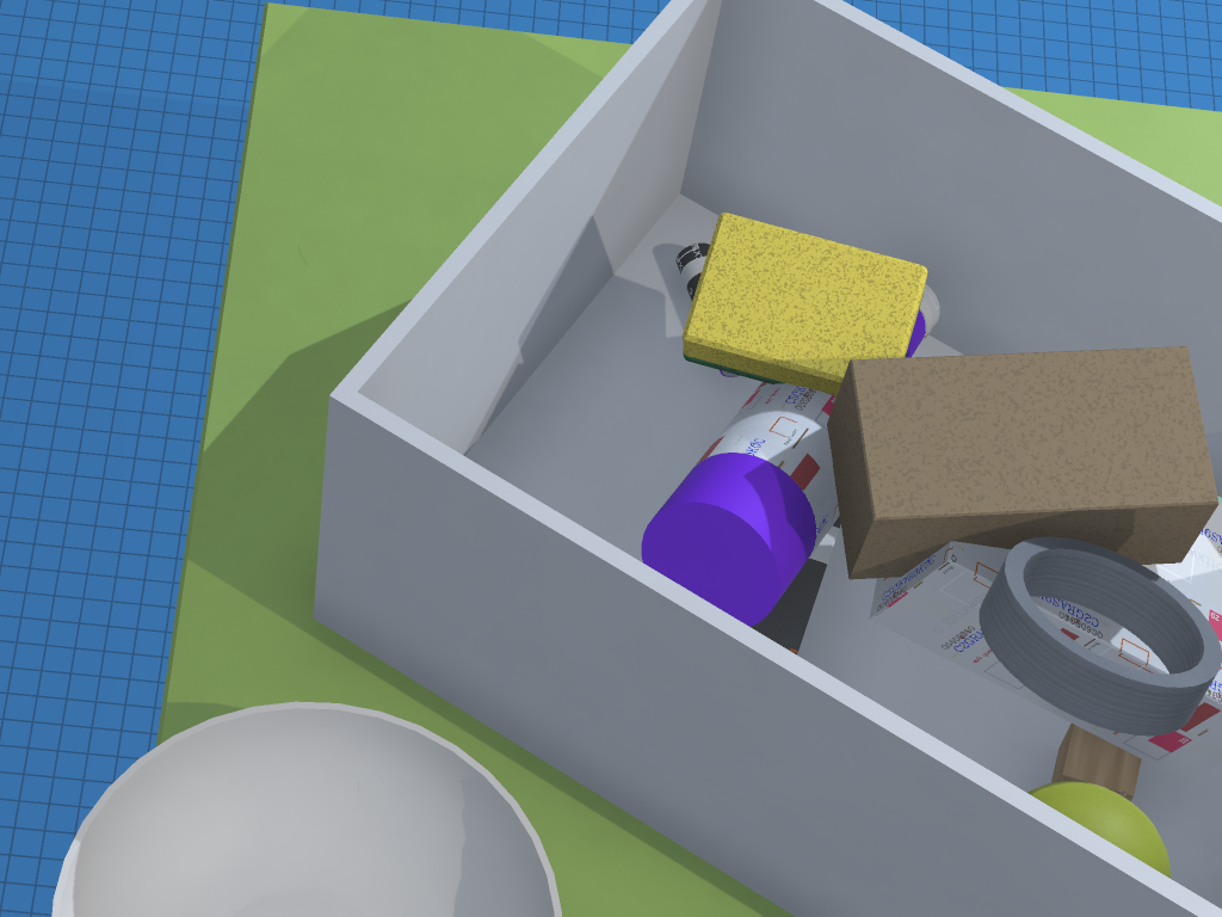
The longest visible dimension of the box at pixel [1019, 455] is 149 millimetres.
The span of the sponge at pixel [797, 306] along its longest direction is 90 millimetres.
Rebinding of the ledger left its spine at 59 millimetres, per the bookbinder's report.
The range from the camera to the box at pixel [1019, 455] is 1217 millimetres.
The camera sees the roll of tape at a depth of 1154 millimetres.
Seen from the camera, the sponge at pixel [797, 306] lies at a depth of 1284 millimetres.
